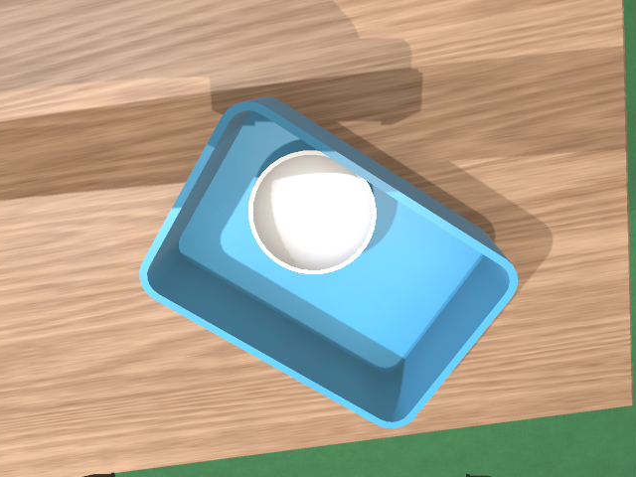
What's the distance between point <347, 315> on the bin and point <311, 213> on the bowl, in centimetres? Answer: Around 9 cm, point to point.
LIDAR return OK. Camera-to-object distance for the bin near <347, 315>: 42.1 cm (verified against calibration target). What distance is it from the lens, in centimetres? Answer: The depth is 42.1 cm.
